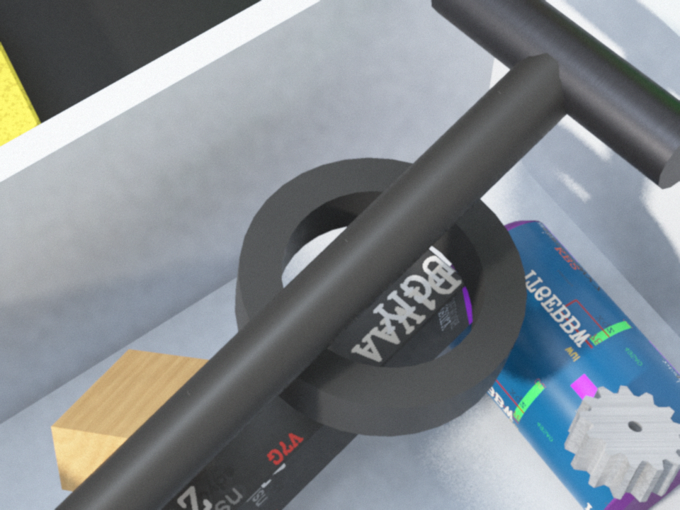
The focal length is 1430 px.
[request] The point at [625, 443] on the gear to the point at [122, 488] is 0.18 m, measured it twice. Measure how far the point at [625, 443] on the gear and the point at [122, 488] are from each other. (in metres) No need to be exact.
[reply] 0.18 m
